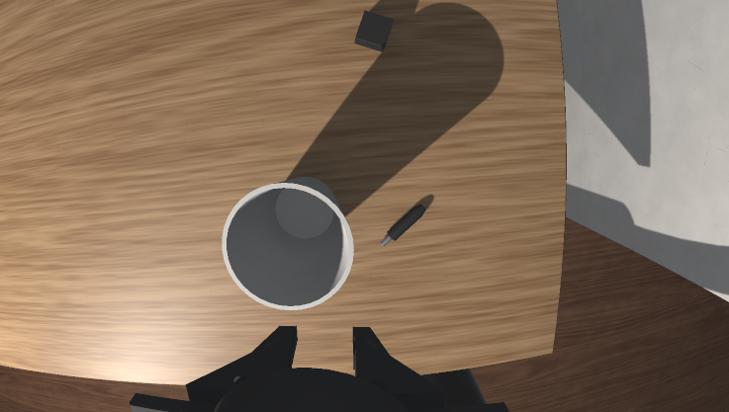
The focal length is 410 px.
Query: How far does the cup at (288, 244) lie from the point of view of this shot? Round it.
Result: 0.33 m
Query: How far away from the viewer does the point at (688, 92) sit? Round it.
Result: 0.49 m
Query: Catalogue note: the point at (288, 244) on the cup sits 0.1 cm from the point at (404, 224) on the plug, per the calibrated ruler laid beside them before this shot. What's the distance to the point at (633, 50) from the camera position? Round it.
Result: 0.61 m
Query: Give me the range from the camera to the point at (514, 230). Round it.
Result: 0.37 m
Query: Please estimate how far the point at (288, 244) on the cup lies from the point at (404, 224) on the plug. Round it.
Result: That 0.1 cm doesn't fit this picture. I'd estimate 0.1 m.
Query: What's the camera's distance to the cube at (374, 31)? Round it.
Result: 0.3 m
